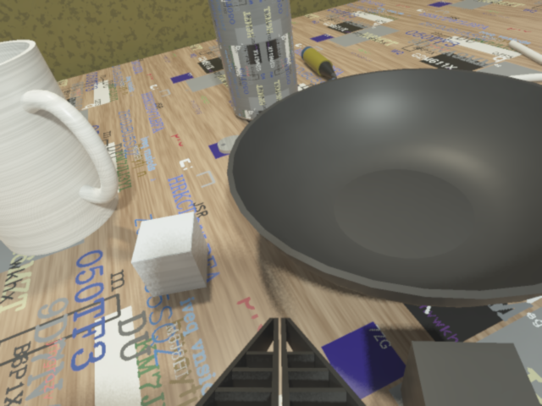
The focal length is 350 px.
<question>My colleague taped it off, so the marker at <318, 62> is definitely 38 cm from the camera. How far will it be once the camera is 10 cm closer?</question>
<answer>28 cm.</answer>
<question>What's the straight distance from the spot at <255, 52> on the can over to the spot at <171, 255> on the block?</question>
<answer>About 18.9 cm.</answer>
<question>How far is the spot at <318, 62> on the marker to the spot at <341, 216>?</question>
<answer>About 23.6 cm.</answer>
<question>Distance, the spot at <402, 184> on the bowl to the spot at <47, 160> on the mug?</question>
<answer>About 21.6 cm.</answer>
